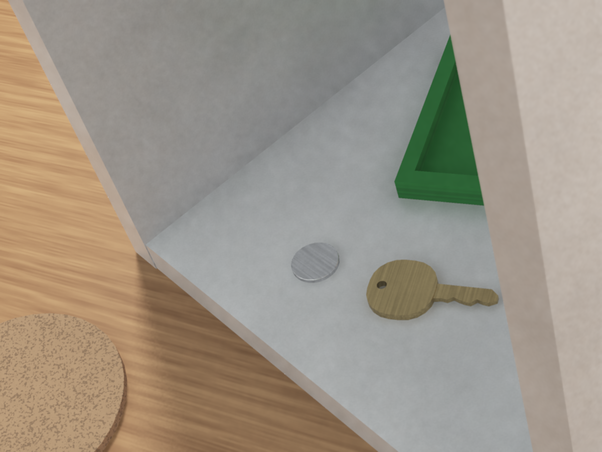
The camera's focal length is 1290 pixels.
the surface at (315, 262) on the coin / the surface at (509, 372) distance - 9.6 cm.
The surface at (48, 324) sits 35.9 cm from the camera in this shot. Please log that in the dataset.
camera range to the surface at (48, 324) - 35.9 cm.
